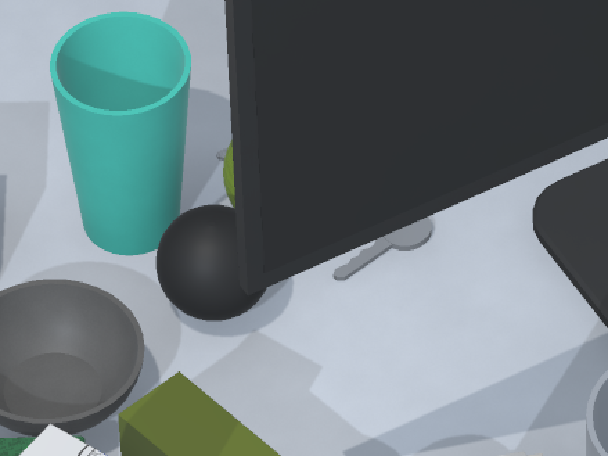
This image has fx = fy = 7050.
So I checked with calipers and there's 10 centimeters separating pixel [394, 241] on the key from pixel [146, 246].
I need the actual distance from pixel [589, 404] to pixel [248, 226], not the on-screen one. approximately 15 centimeters
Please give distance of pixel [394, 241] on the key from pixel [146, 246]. 10 centimeters
